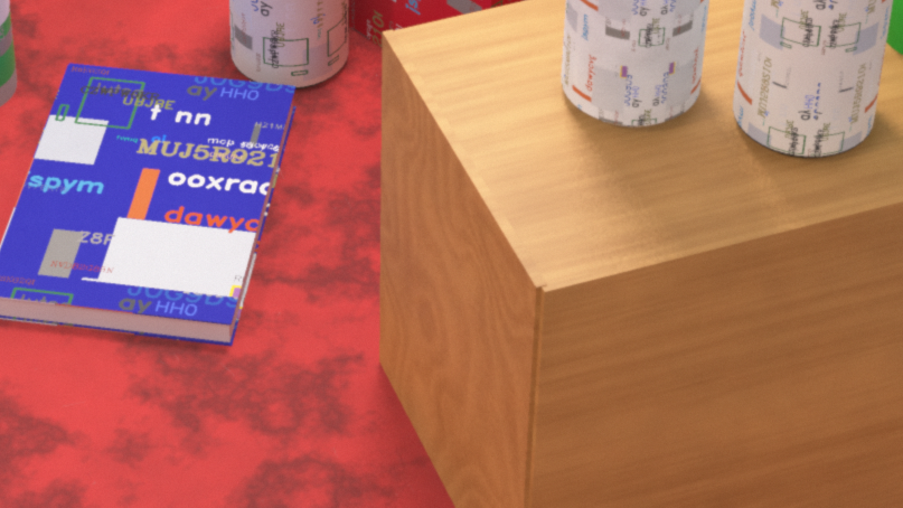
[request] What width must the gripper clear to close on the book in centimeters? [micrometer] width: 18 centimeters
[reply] 18
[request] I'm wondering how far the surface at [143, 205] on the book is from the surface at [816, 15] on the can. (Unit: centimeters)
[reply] 61
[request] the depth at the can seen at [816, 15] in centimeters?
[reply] 151
